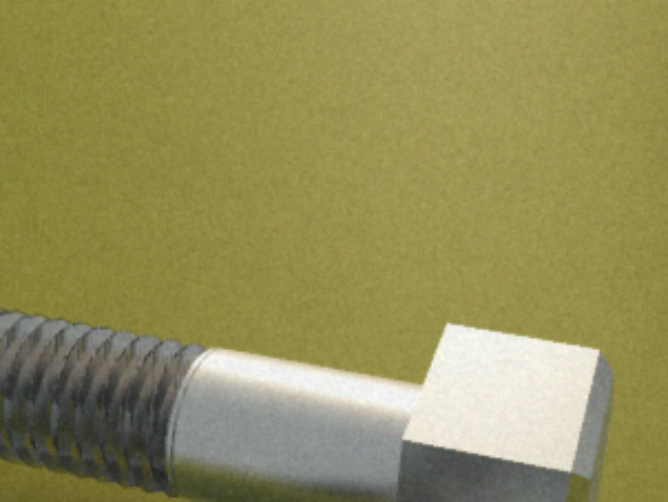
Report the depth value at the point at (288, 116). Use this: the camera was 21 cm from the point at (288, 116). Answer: 21 cm
